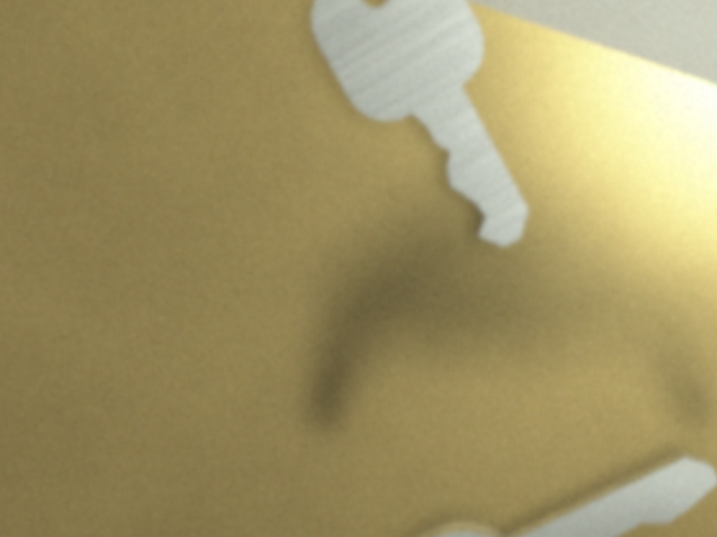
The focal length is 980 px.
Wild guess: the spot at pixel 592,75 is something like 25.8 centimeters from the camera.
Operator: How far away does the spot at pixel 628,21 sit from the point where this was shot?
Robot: Roughly 13.6 centimeters.
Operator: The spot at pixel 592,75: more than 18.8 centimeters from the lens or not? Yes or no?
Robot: no
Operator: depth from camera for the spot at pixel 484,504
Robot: Roughly 14.8 centimeters.
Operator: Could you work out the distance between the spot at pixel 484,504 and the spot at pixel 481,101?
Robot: It's about 6.1 centimeters.
